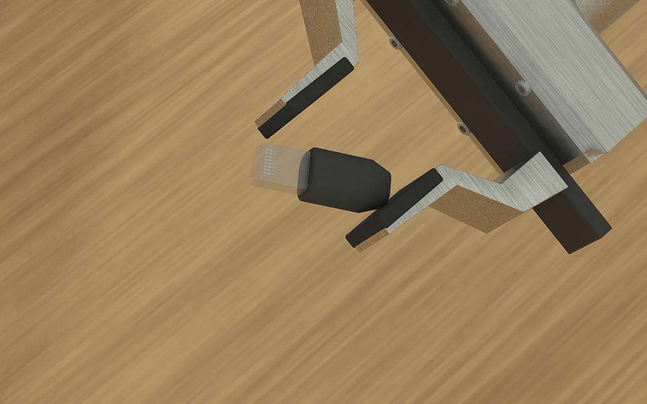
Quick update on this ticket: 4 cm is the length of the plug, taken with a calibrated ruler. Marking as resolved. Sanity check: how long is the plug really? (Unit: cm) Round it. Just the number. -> 4
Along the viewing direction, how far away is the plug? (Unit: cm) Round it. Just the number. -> 62
